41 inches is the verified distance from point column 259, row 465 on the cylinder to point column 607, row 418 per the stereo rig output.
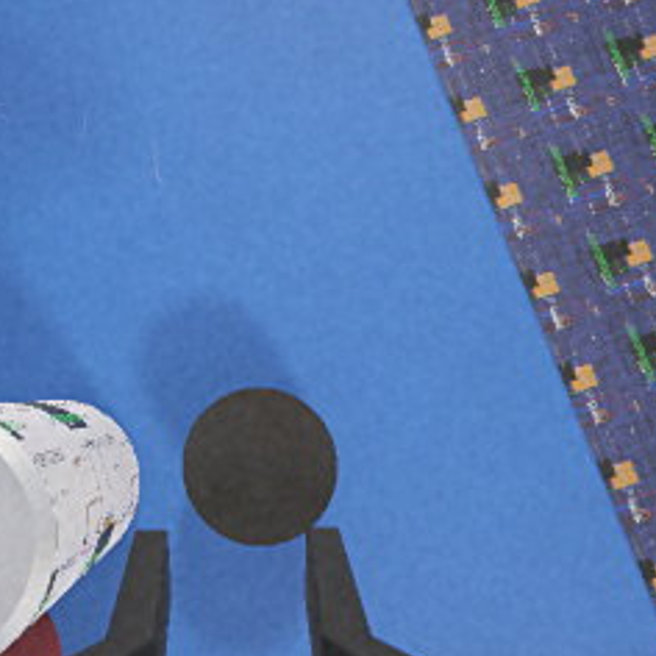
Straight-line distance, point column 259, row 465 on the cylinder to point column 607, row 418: 41 inches.
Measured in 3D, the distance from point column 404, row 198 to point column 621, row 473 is 39.5 inches.
